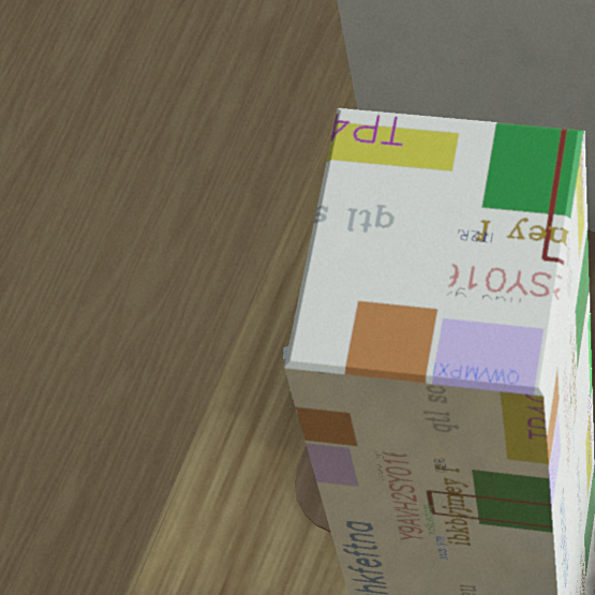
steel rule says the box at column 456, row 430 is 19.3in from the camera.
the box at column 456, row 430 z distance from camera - 19.3in
